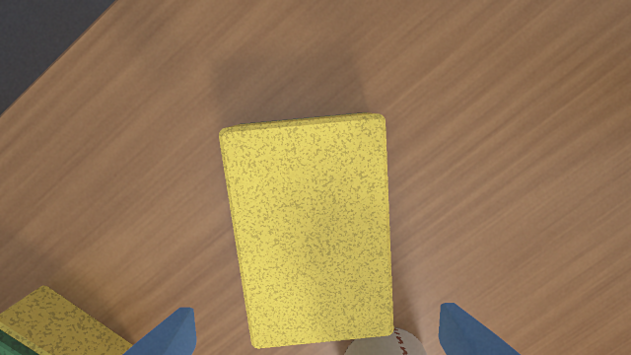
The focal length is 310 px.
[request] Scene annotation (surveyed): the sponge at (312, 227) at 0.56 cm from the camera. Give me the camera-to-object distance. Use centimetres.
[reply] About 14.4 cm, going by the photo. Is 0.56 cm a typo?
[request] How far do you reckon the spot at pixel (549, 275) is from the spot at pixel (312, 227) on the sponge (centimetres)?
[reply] ~15.6 cm
